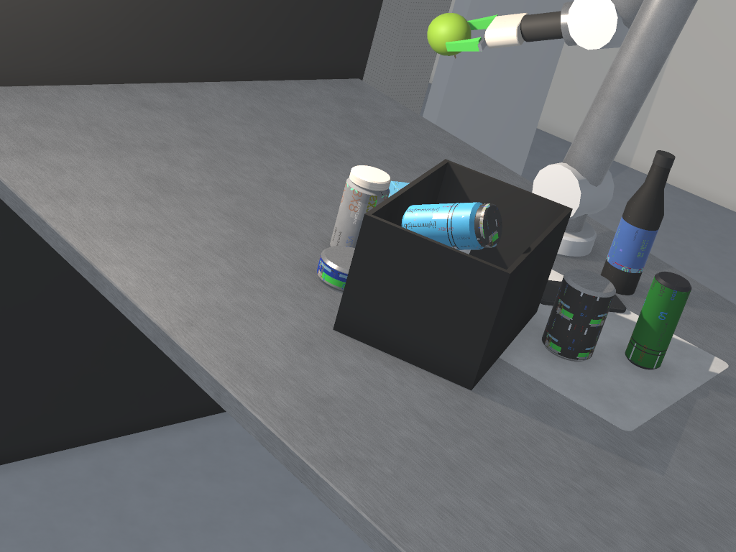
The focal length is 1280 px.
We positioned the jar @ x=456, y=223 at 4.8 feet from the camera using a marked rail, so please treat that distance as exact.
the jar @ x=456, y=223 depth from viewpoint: 4.8 feet.
